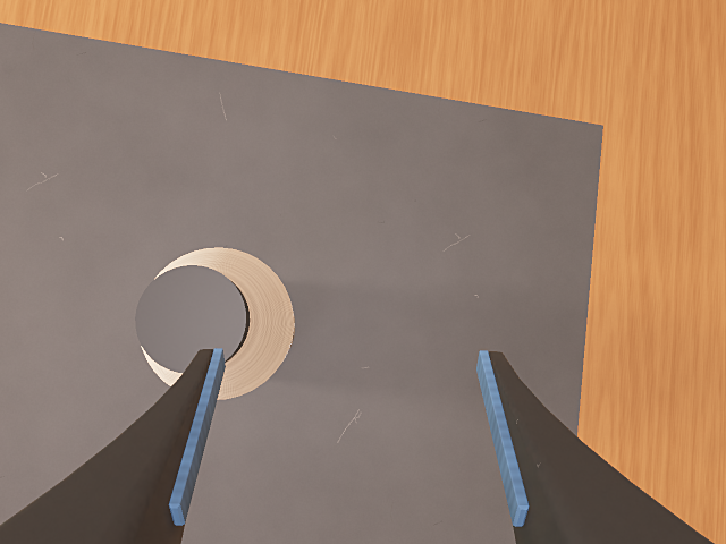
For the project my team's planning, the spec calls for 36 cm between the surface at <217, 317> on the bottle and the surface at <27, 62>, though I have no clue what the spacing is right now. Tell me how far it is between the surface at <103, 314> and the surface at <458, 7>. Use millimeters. 281 mm.
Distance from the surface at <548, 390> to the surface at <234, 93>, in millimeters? 255 mm.
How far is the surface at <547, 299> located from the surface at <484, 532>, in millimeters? 139 mm.
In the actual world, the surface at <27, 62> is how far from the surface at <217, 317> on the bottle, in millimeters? 267 mm.
